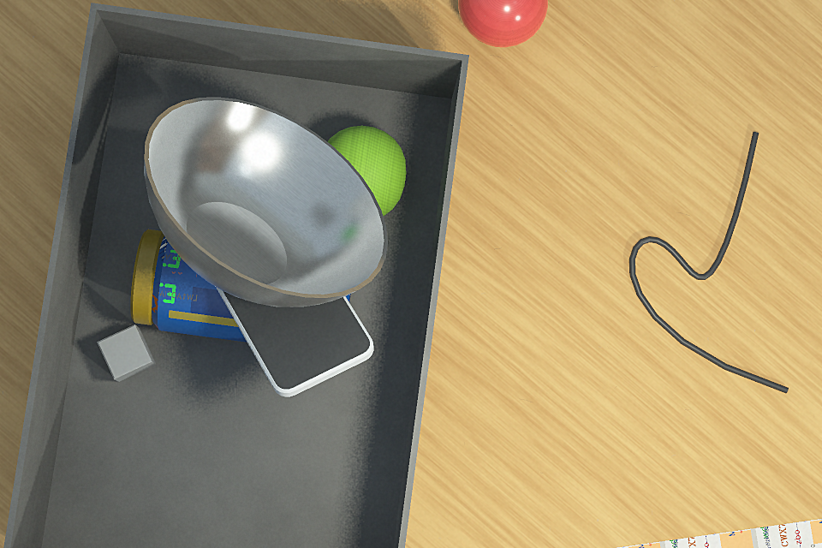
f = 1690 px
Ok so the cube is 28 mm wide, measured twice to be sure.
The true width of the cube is 28 mm.
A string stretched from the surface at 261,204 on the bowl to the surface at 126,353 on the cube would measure 132 mm.
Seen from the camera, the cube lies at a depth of 1072 mm.
